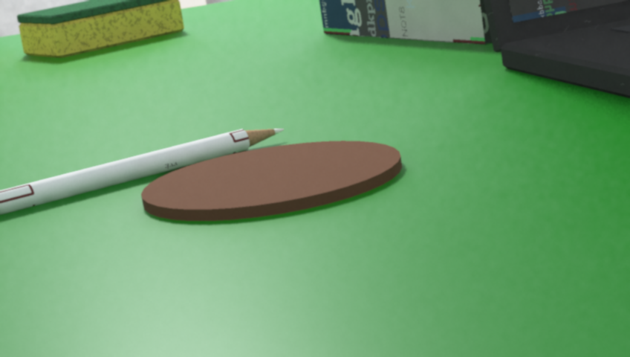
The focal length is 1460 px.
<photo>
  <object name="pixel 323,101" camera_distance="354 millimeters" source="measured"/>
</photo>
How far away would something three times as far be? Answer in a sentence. That would be 1062 millimeters.
